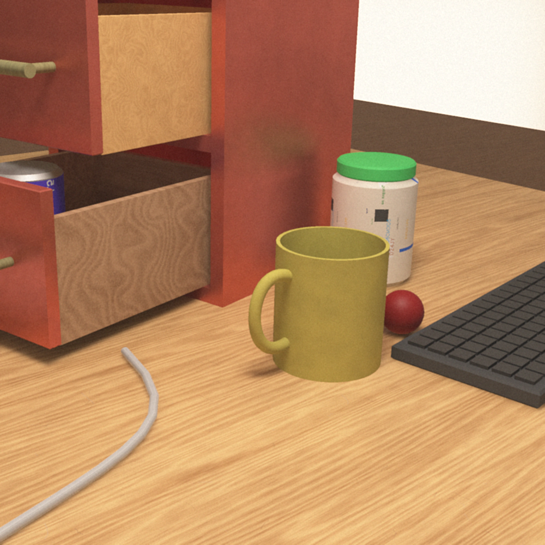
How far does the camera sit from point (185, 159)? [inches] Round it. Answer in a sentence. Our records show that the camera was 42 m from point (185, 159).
That 42 m doesn't fit this picture. I'd estimate 42 inches.
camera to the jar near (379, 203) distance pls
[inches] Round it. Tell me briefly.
Estimated at 33 inches.
